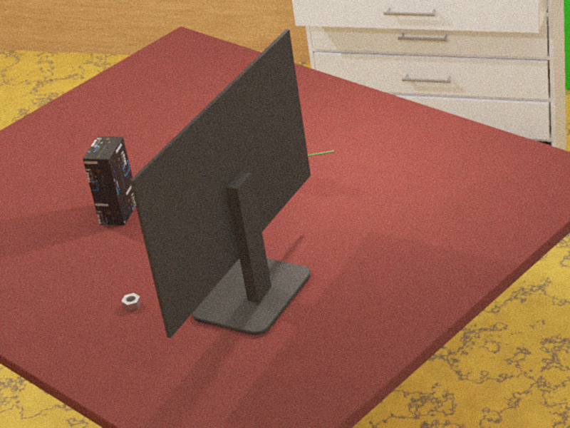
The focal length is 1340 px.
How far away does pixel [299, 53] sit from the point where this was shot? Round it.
approximately 5.3 m
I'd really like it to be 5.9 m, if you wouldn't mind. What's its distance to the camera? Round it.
approximately 5.3 m
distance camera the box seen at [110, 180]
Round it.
approximately 2.9 m
